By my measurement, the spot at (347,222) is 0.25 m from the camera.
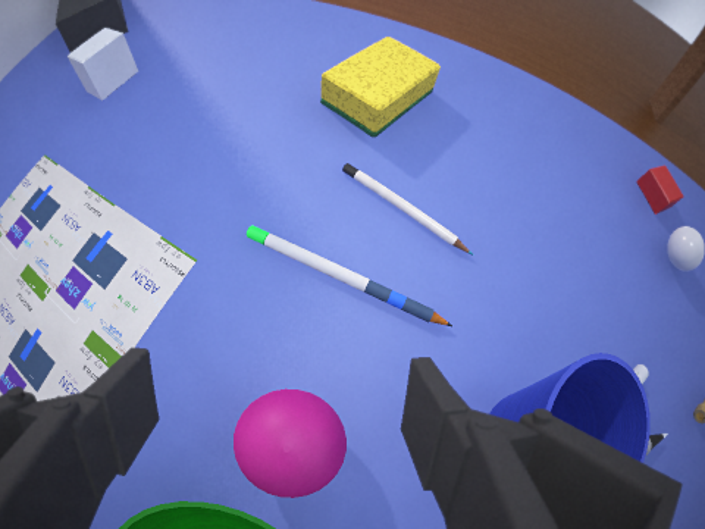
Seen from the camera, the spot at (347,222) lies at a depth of 0.25 m.
